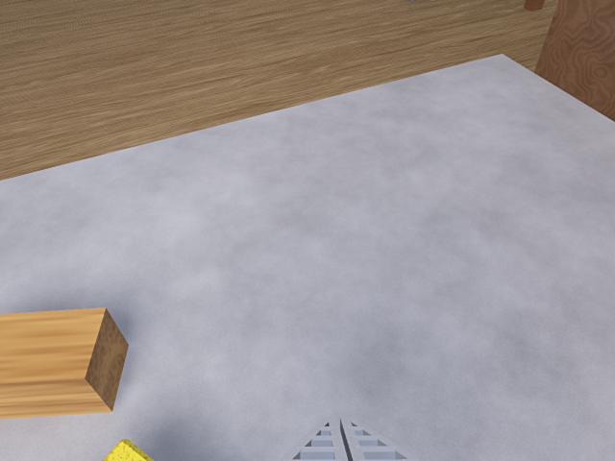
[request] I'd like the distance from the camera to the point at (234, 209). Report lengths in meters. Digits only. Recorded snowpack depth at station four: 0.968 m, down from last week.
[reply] 0.346
